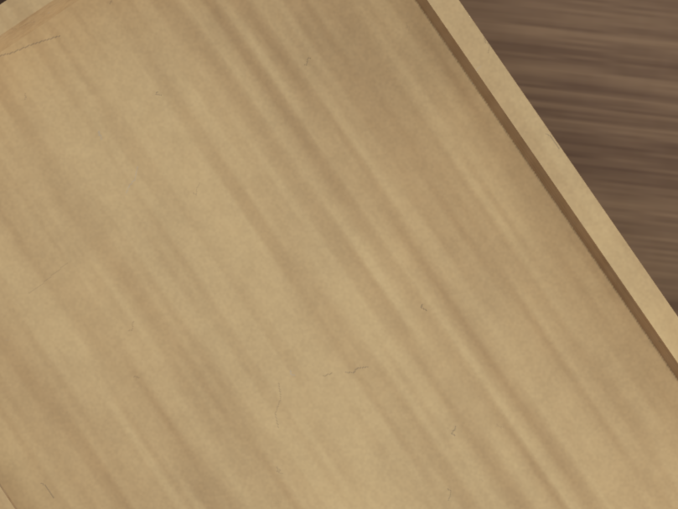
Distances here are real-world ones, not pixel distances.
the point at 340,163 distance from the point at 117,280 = 0.05 meters
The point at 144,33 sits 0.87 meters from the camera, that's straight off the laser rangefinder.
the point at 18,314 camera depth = 0.86 meters
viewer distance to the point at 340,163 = 0.87 meters
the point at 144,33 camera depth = 0.87 meters
